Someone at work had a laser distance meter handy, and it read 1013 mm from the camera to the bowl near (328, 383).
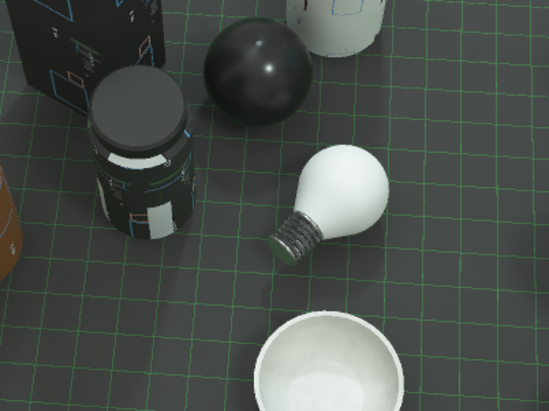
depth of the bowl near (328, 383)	1013 mm
